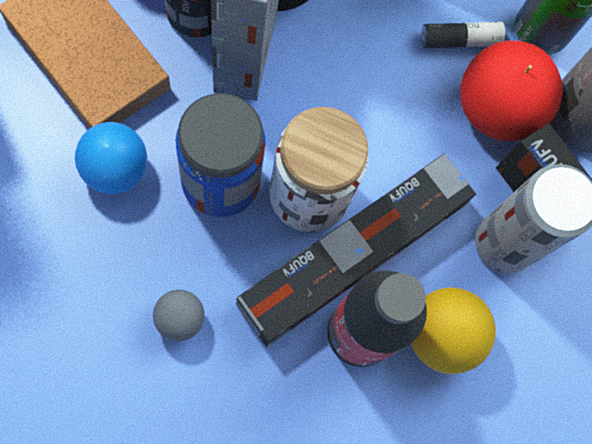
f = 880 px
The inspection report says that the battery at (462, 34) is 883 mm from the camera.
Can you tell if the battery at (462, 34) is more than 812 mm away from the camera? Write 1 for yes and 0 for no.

1

